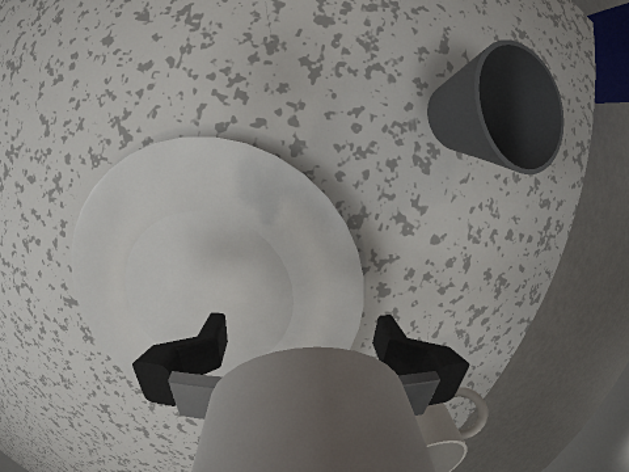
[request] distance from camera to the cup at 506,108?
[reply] The camera is 0.168 m from the cup at 506,108.
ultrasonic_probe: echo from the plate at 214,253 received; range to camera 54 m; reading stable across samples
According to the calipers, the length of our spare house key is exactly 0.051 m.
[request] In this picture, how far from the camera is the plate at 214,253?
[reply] Roughly 0.205 m. The 54 m figure must have the wrong number or unit.
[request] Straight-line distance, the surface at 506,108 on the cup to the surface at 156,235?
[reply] roughly 0.279 m
